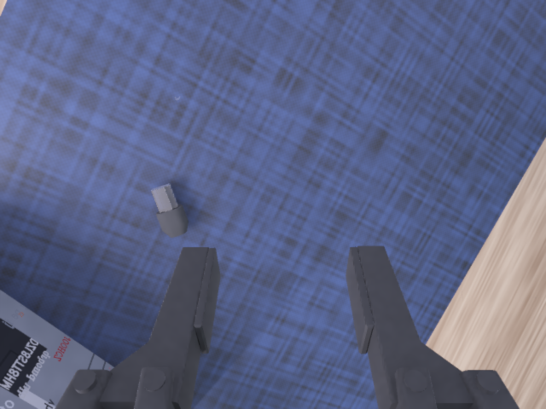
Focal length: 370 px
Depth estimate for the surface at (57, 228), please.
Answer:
~0.232 m
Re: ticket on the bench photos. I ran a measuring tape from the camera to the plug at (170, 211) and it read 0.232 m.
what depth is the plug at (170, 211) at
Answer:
0.232 m
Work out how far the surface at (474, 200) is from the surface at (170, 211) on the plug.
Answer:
~0.236 m
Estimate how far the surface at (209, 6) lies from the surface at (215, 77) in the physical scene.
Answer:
~0.04 m
